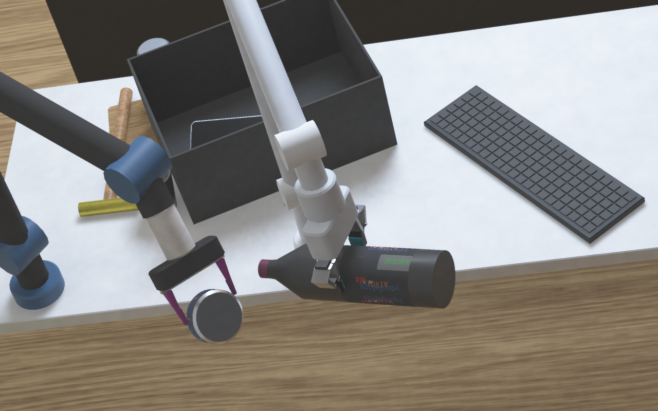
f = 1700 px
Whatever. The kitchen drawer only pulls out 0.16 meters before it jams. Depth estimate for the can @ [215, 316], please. 2.62 meters.
